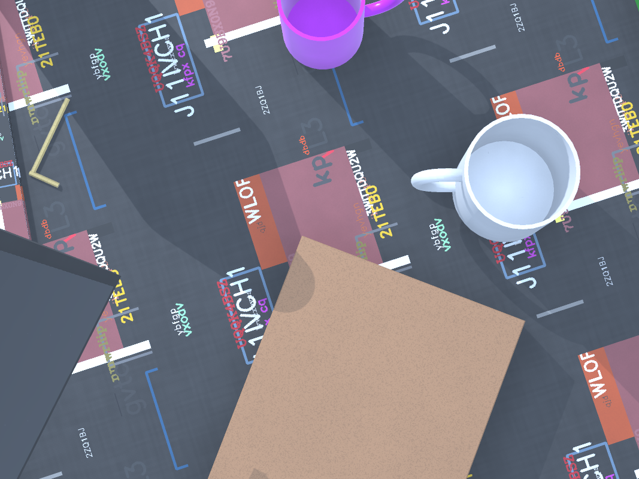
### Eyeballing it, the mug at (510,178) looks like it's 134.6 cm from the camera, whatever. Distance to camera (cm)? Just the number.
112.1

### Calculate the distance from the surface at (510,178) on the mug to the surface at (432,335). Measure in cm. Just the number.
14.9

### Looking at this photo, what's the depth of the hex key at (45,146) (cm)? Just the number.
113

